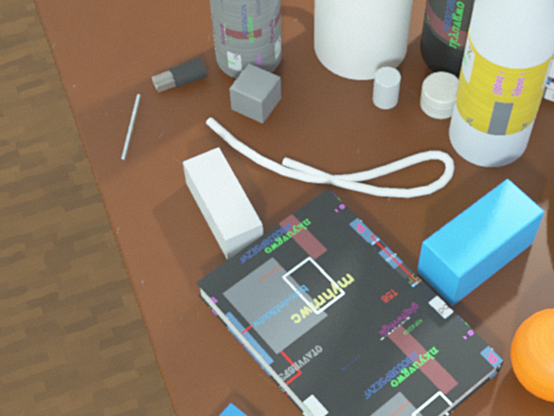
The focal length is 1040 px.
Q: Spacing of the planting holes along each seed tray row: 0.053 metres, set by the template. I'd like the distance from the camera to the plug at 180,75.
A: I'd say 0.821 metres.
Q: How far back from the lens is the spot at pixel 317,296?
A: Around 0.705 metres.
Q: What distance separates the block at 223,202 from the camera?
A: Somewhere near 0.736 metres.
